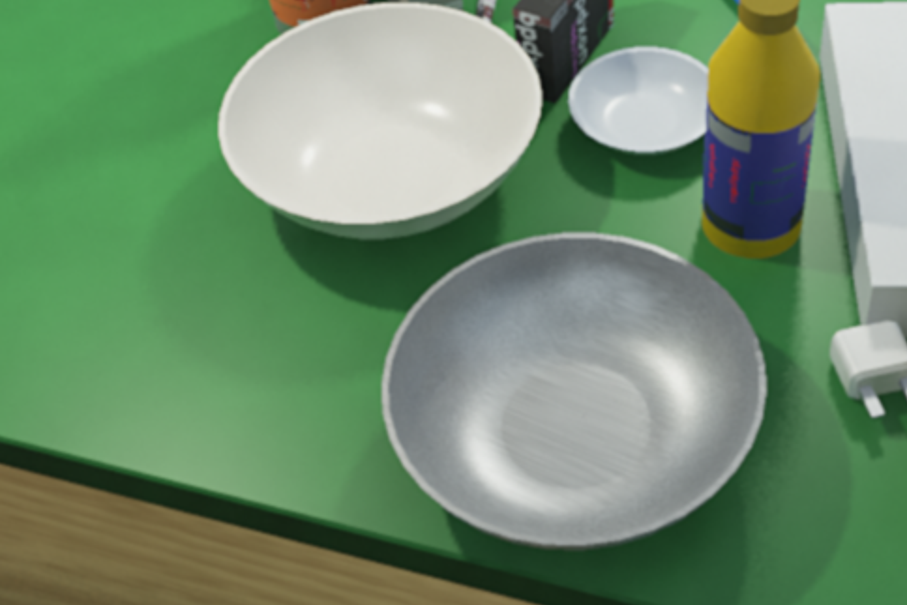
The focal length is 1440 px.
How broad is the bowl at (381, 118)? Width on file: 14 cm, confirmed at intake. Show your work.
Real size = 14.0 cm (as stated)
So the width is 14.0 cm.
